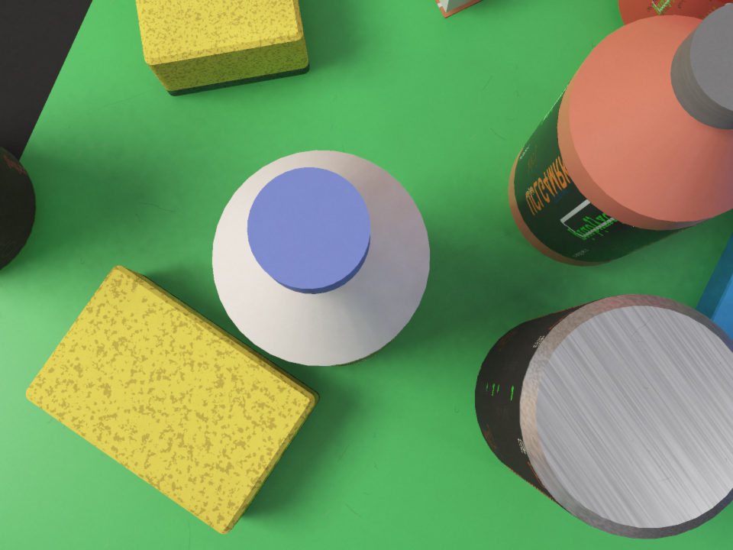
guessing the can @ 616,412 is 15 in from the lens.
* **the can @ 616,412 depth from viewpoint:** 9 in
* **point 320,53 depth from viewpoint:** 14 in
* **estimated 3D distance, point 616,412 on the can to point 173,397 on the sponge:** 7 in
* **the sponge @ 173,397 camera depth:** 12 in
